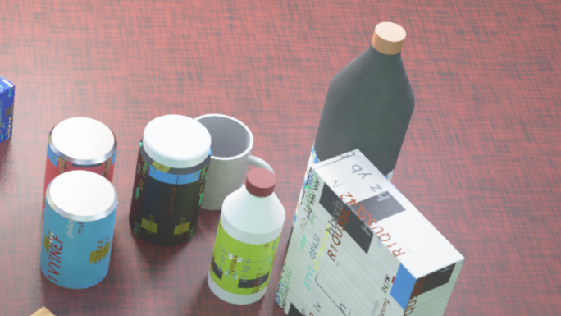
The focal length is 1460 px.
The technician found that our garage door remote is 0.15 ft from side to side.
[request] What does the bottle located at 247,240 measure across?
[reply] The width of the bottle located at 247,240 is 0.2 ft.
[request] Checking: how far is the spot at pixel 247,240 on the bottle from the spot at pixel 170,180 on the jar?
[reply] The Euclidean distance from the spot at pixel 247,240 on the bottle to the spot at pixel 170,180 on the jar measures 0.4 ft.
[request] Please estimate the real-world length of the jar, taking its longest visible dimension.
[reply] Along its longest axis, the jar measures 0.5 ft.
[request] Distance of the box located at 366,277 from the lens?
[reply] Measured from the camera, the box located at 366,277 is 4.6 ft away.
